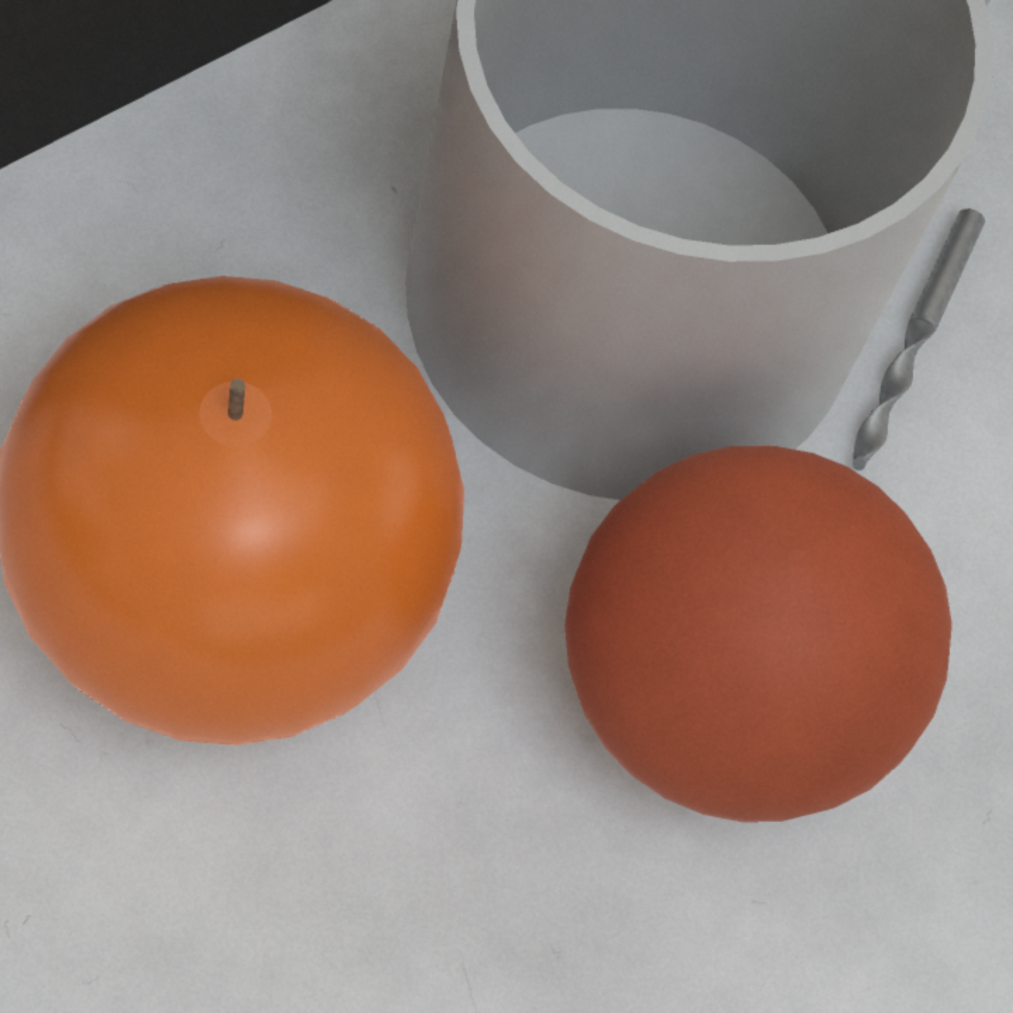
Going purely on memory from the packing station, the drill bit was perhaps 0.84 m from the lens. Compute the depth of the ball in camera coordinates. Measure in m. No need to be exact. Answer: Approx. 0.44 m.
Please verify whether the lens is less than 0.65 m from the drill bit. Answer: Yes.
